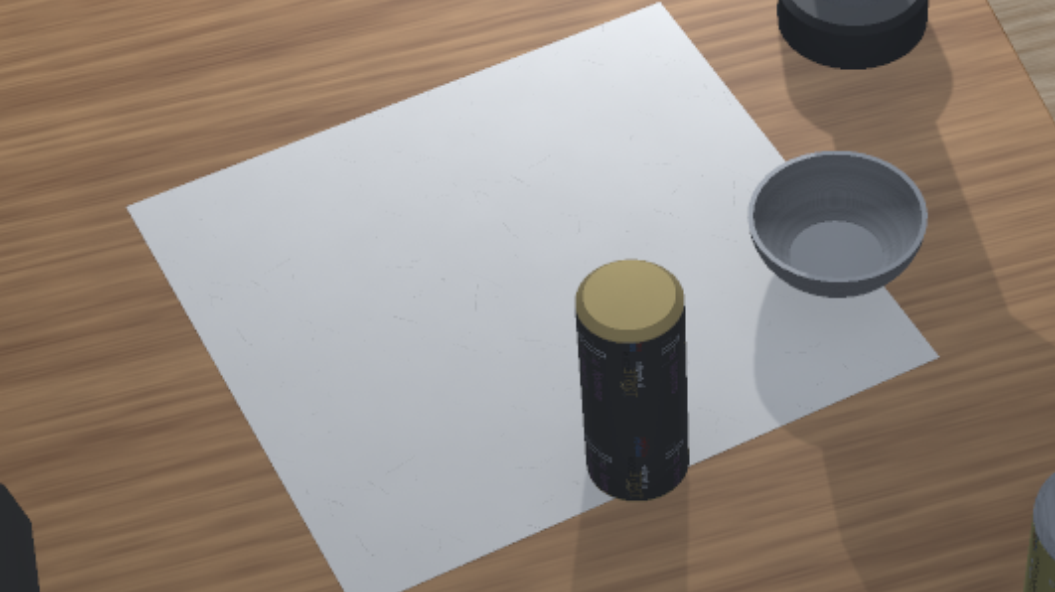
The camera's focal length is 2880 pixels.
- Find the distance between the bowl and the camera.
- 1.59 meters
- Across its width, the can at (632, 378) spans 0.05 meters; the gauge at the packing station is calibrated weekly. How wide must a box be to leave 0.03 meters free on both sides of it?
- 0.11 meters
